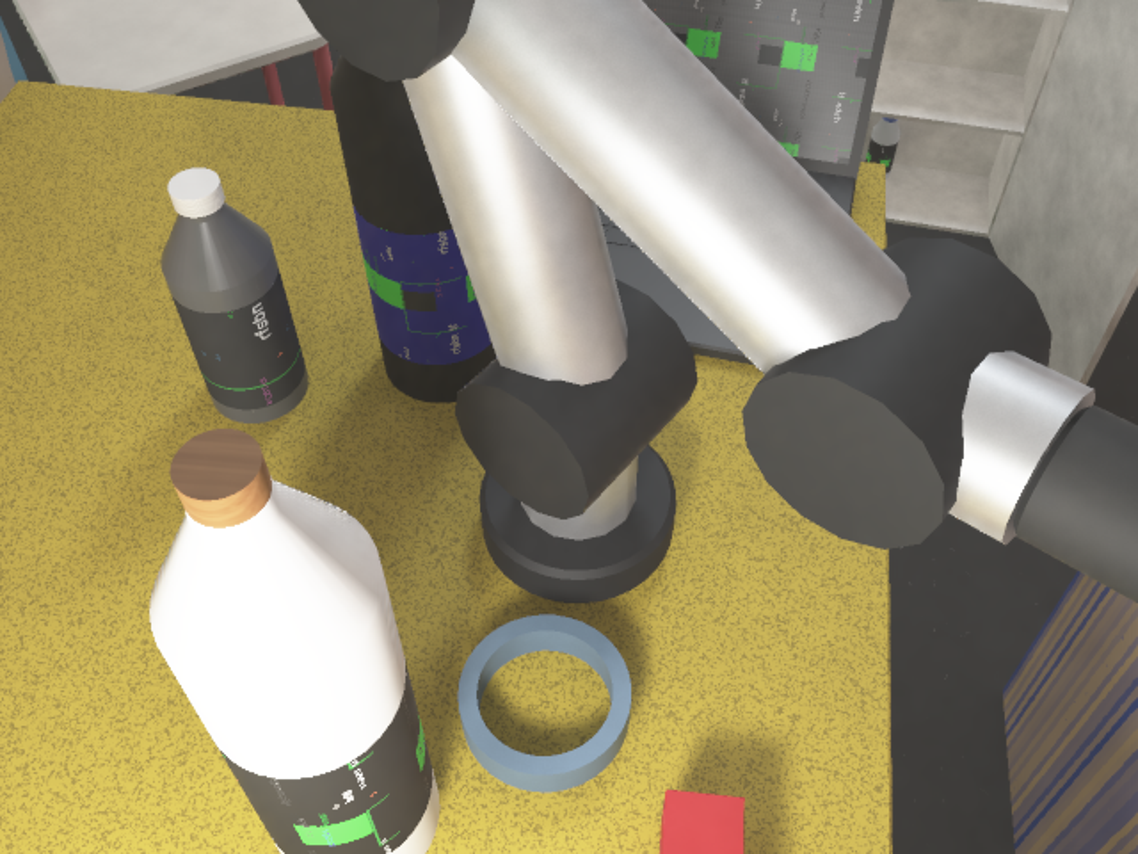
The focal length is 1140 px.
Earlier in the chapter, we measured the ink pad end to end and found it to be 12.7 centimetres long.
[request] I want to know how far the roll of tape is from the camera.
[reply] approx. 66.8 centimetres
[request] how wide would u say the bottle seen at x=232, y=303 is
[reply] approx. 6.6 centimetres
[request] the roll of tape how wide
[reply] approx. 9.4 centimetres
